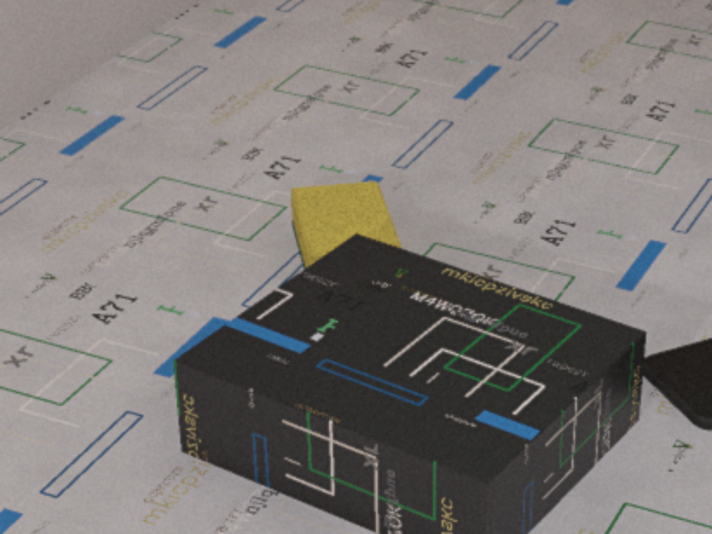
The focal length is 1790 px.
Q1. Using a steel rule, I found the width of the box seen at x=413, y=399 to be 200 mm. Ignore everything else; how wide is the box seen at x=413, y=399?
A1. 200 mm

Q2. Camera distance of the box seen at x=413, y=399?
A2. around 870 mm

